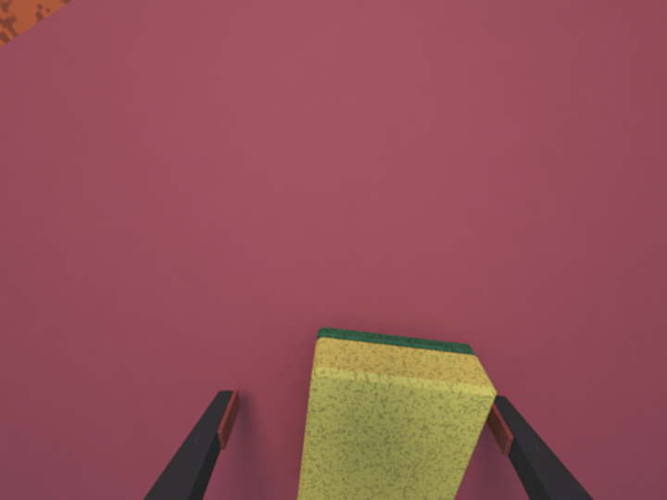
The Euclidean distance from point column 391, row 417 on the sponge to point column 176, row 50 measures 0.14 meters.
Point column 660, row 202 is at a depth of 0.107 meters.
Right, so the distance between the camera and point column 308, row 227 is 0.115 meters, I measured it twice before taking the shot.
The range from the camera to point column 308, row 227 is 0.115 meters.
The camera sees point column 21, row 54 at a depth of 0.098 meters.
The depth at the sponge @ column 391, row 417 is 0.112 meters.
